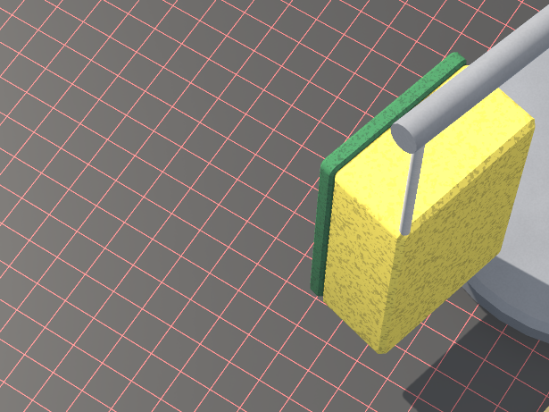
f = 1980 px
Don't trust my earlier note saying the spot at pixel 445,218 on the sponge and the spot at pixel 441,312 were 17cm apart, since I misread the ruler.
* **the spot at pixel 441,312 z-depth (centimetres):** 78.7
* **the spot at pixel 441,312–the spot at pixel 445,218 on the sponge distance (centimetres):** 13.1
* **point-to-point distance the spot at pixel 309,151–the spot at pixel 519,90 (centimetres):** 8.9
